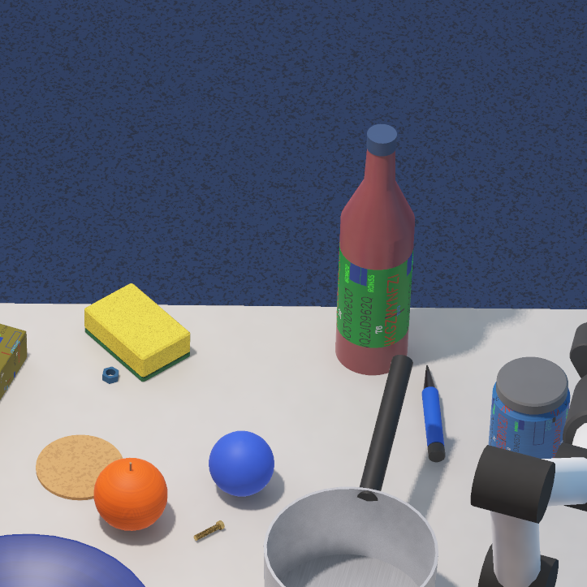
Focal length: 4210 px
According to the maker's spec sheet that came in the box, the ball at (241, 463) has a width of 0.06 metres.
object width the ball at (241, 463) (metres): 0.06
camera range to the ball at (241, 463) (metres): 3.88
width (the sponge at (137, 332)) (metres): 0.07
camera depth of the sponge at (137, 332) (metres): 4.04
